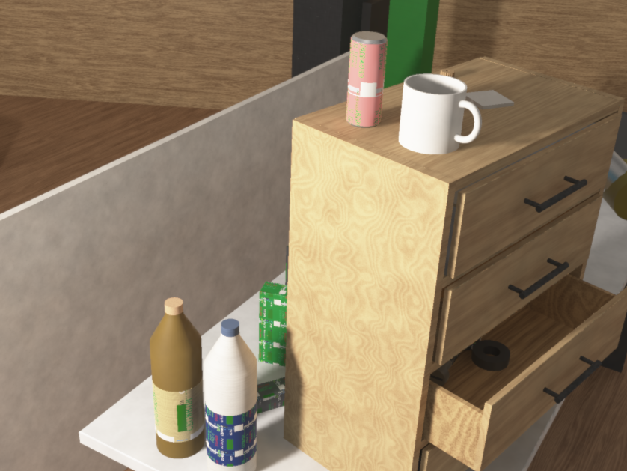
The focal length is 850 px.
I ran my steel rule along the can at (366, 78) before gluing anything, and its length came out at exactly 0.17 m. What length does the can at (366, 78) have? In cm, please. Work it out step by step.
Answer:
Physical size = 17.0 cm, as given
No estimate is needed, so the answer is 17.0 cm.
